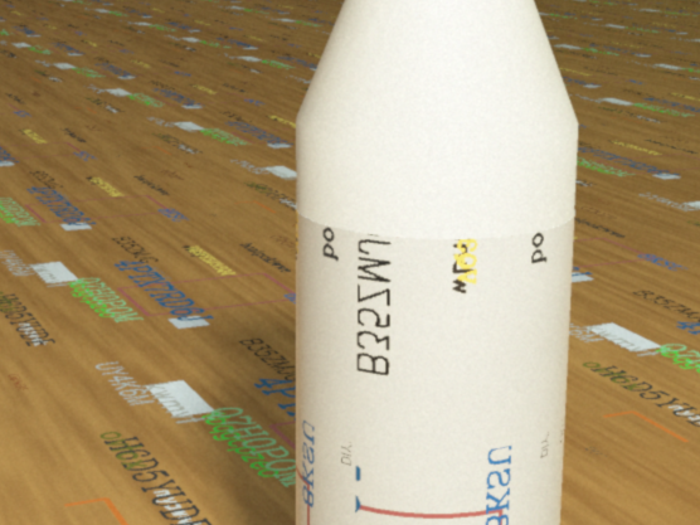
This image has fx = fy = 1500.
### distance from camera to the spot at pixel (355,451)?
0.273 metres

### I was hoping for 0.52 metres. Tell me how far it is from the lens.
0.273 metres

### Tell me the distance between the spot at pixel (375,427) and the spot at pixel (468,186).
0.047 metres

